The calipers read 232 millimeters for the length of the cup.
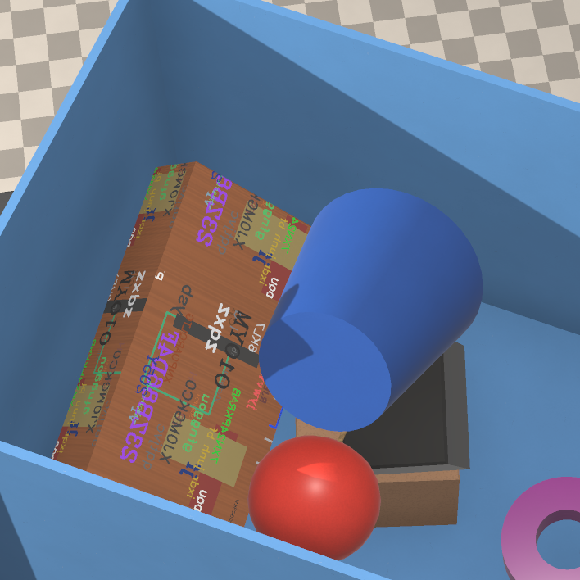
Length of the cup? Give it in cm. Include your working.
Actual span = 23.2 cm (as stated)
Answer: 23.2 cm
